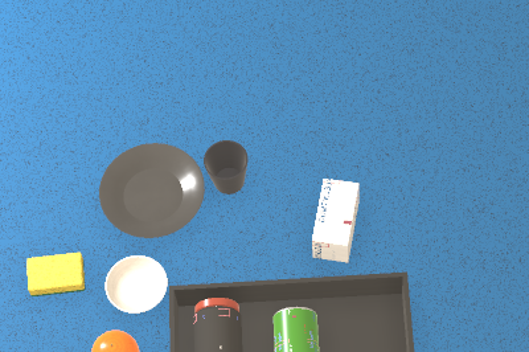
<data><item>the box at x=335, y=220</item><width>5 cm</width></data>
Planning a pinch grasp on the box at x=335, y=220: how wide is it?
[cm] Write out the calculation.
Actual size = 5.0 cm (your figure)
Answer: 5.0 cm
